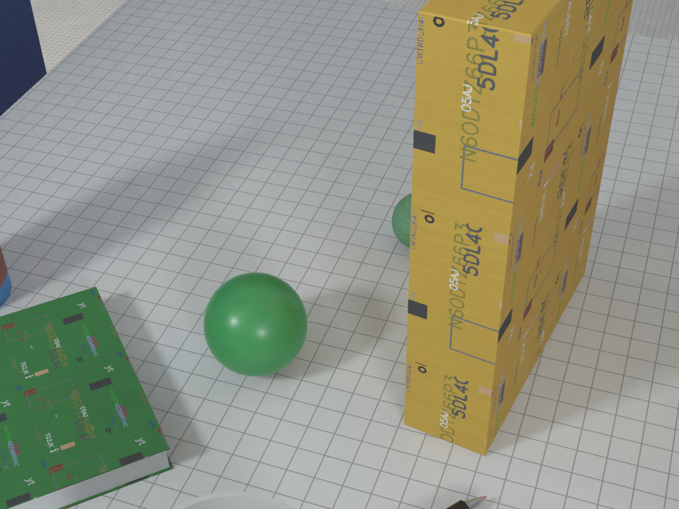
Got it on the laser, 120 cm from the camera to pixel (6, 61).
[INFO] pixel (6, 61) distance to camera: 120 cm
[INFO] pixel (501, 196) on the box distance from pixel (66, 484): 28.8 cm
